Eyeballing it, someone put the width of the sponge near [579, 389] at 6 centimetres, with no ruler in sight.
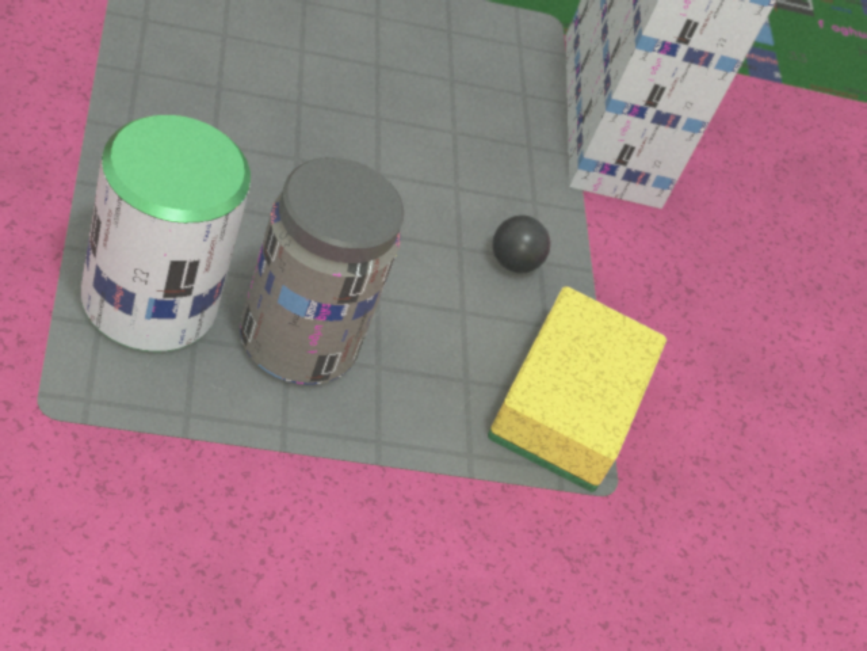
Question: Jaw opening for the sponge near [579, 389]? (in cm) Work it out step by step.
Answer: Distance ≈ 84.7 cm
Edges: (524, 361), (633, 417)
Apparent size = √((633 − 524)² + (417 − 361)²) = 123 px
Focal length ≈ 1550 px
Real size = distance × apparent size ÷ focal length = 84.7 × 123 ÷ 1550 = 6.7 cm
